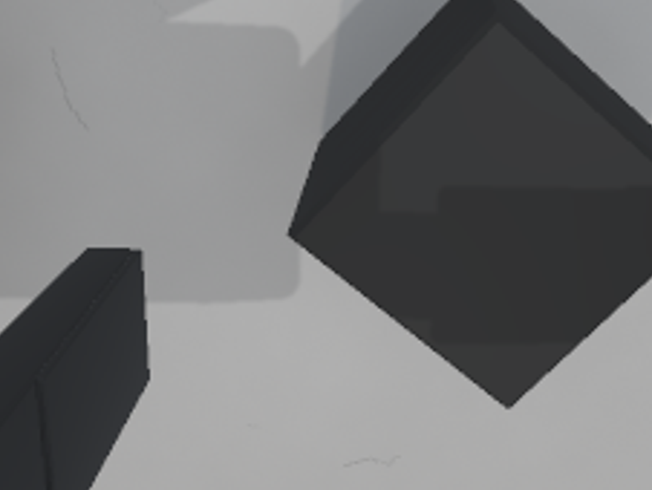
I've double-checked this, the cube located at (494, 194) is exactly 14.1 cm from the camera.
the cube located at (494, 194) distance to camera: 14.1 cm.
